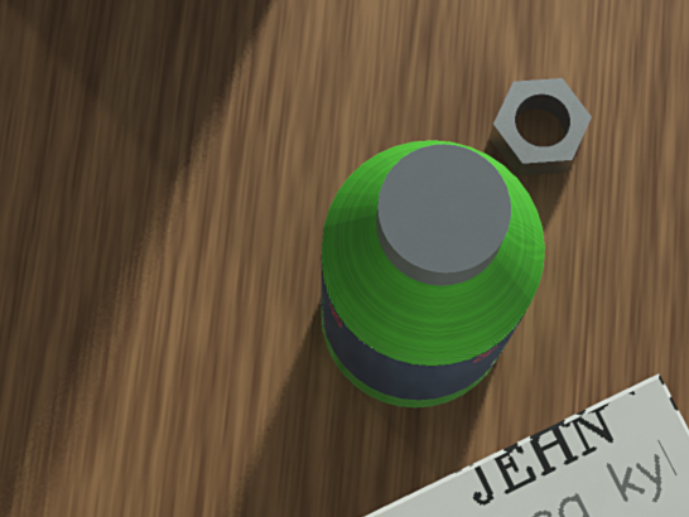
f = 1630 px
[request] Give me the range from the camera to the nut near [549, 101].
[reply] Roughly 0.489 metres.
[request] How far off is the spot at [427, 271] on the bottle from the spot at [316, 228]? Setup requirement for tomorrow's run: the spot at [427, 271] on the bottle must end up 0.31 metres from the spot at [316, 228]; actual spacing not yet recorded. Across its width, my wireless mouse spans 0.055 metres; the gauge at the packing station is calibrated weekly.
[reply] About 0.127 metres apart.
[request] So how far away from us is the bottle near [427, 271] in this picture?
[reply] About 0.364 metres from the camera.
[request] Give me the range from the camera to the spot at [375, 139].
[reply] It's about 0.494 metres away.
